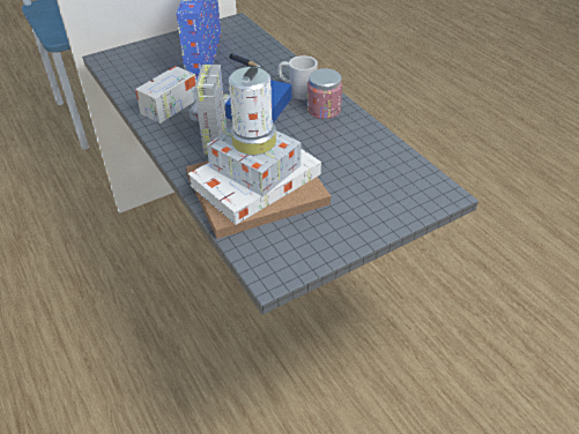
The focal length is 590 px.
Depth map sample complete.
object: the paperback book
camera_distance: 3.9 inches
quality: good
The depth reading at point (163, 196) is 86.1 inches.
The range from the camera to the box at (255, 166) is 43.2 inches.
